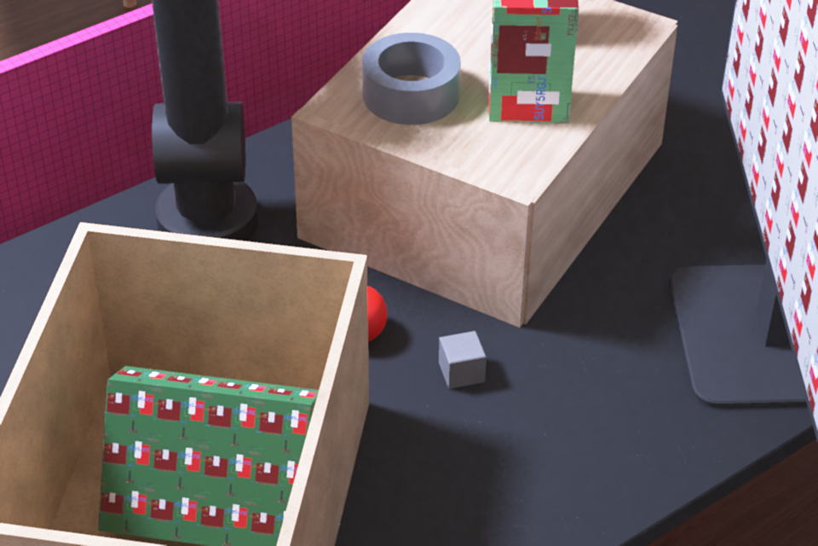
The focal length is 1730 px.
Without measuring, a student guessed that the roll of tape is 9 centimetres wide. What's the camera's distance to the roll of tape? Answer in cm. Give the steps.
Actual span ~ 11.0 cm
Edges: (362, 78), (459, 78)
Apparent span = 459 - 362 = 97 px
Distance from the camera = focal length * actual span / apparent span = 1730 * 11.0 / 97 = 196.2 cm
